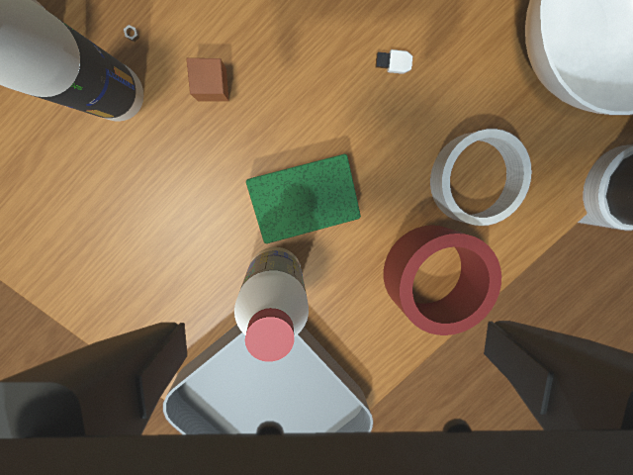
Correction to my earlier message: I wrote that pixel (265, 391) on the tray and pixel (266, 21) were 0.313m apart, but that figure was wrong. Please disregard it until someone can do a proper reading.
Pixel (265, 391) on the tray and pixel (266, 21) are 0.367m apart.
